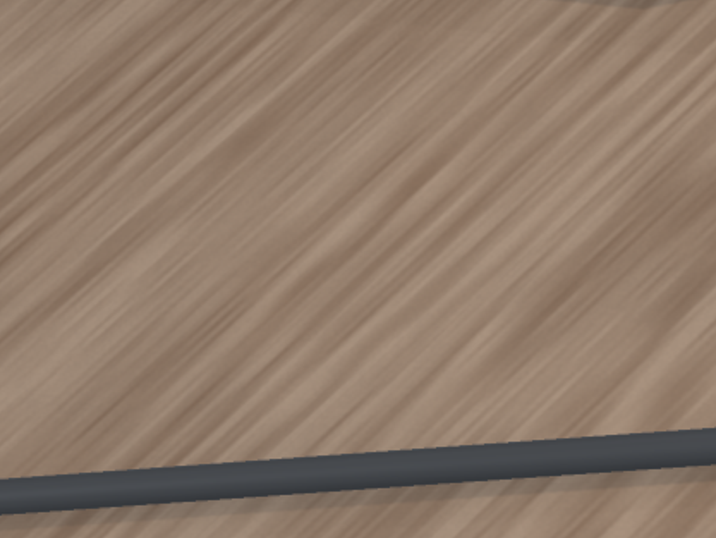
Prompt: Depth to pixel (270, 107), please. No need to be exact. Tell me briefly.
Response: 0.5 m, roughly.

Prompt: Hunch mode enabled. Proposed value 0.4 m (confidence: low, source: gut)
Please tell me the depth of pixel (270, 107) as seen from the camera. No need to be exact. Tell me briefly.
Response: Pixel (270, 107) sits about 0.5 m away.

